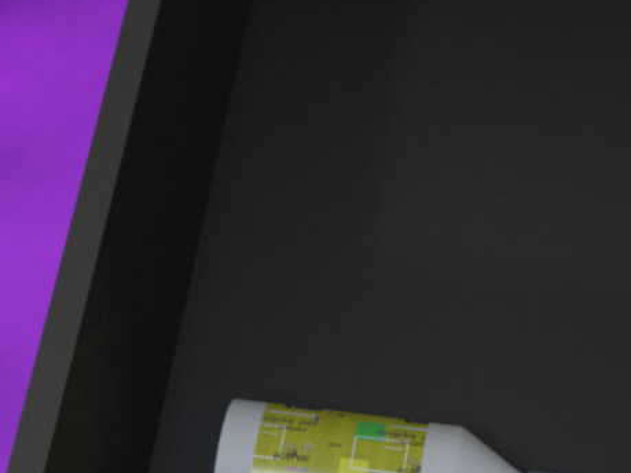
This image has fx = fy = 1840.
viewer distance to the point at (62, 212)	35 in
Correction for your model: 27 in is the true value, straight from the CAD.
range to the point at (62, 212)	27 in
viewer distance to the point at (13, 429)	25 in
